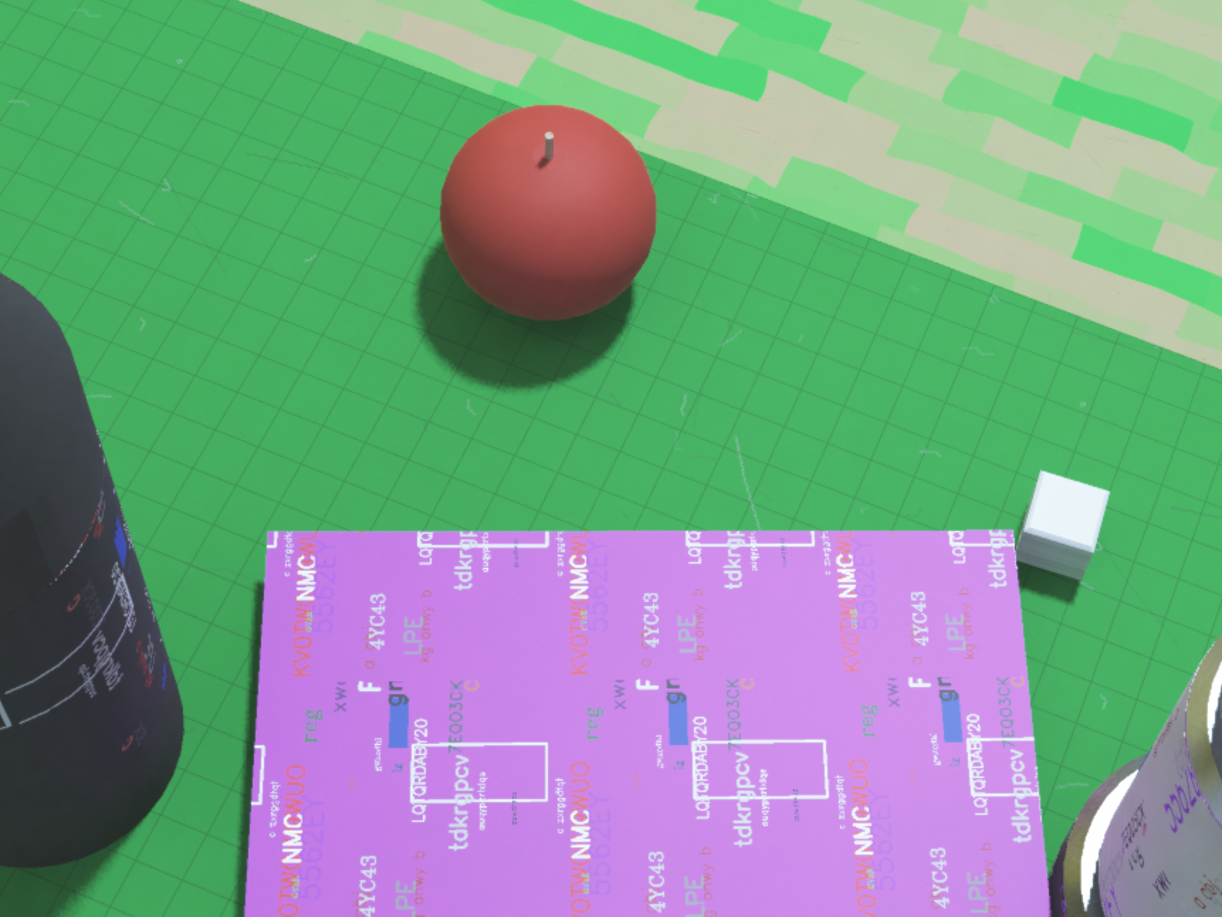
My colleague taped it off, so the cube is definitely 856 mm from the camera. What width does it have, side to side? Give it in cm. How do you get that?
Depth = 85.6 cm (as stated)
Endpoints: (1026, 515), (1097, 536)
Span in pixels = √((1097 - 1026)² + (536 - 515)²) = 74 px
Focal length ≈ 2520 px
Real span = depth · span in pixels / focal length = 85.6 · 74 / 2520 = 2.5 cm
